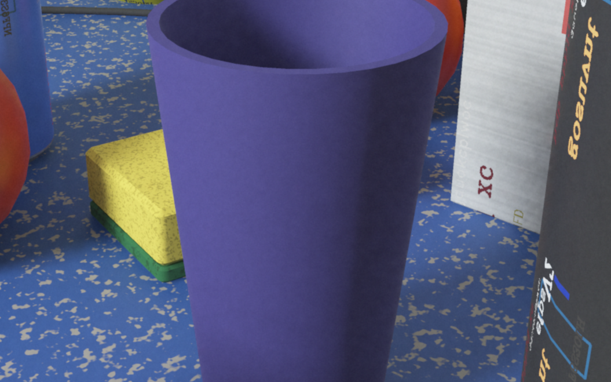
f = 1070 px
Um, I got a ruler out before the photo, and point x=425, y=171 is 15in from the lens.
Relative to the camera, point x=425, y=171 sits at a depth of 15in.
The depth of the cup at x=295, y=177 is 8.2in.
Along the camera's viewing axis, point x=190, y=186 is 8.7in out.
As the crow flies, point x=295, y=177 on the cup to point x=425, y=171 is 7in.
